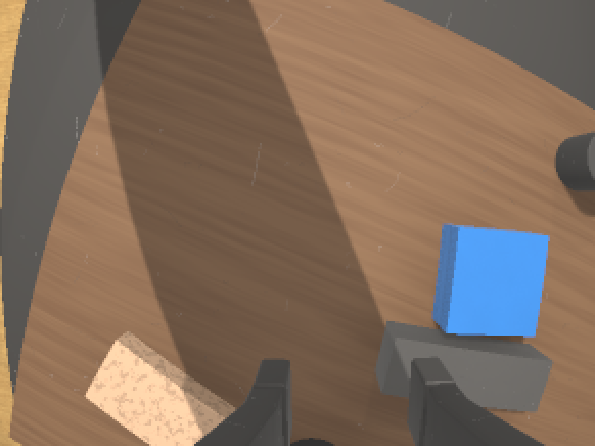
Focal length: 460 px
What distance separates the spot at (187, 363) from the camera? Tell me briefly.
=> Around 10.7 in.
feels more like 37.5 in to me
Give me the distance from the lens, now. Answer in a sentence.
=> The camera is 10.7 in from the spot at (187, 363).
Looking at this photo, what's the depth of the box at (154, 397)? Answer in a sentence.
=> I'd estimate 10 in.
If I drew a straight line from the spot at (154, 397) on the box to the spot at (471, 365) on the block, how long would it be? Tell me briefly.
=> 7.4 in or so.
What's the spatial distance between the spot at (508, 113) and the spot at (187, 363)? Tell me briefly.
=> About 10 in apart.
